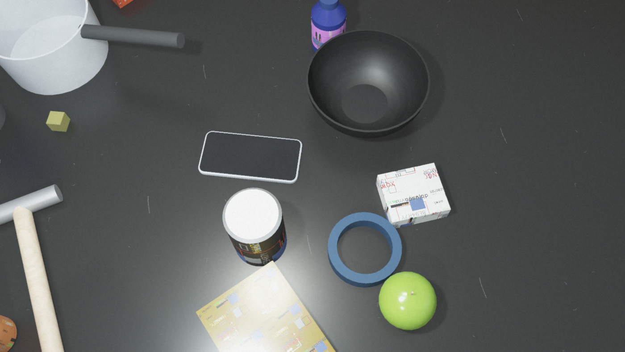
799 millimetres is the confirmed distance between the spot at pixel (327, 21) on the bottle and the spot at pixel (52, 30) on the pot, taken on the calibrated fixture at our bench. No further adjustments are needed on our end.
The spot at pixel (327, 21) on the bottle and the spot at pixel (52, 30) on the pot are 799 millimetres apart.
